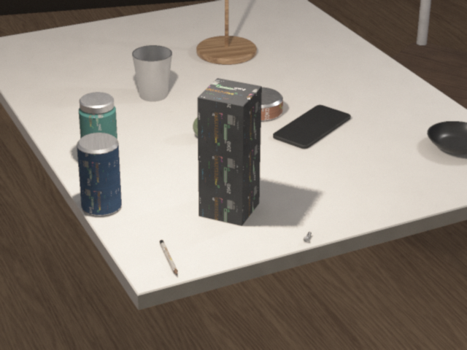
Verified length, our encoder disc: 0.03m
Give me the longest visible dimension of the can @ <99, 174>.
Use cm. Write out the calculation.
Distance from the camera ≈ 176.6 cm
Opposite edges: (96, 132), (102, 215)
Span in the image = √((102 - 96)² + (215 - 132)²) = 83 px
Focal length ≈ 1100 px
Real span = distance from the camera · span in the image / focal length = 176.6 · 83 / 1100 = 13.3 cm
